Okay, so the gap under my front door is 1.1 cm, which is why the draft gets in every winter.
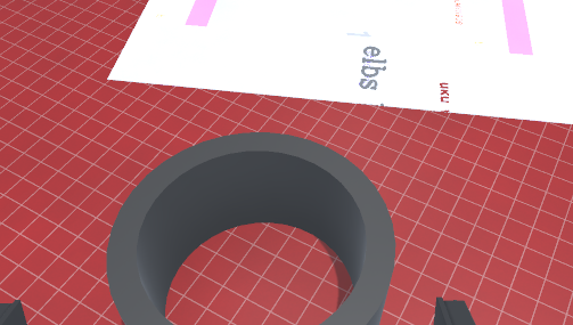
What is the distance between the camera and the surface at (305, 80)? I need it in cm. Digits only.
30.6
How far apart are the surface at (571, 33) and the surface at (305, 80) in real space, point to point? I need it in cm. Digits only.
16.4
